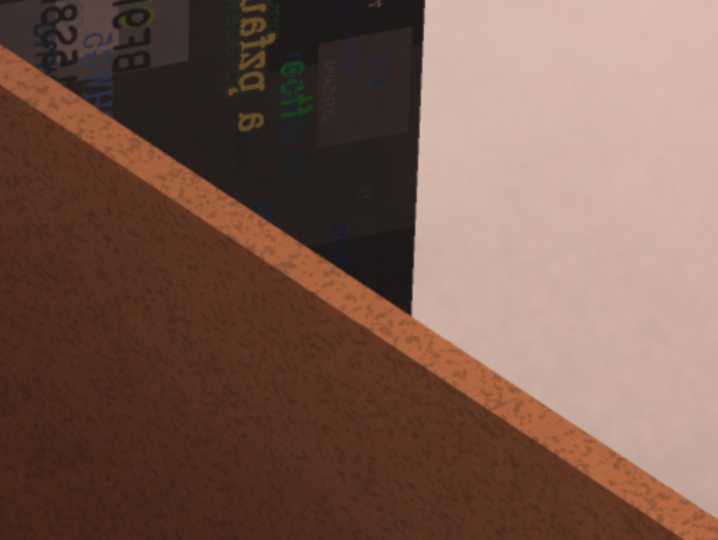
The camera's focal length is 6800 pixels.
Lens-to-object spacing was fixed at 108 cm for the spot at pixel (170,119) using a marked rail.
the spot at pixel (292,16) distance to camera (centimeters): 107
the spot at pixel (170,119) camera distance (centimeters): 108
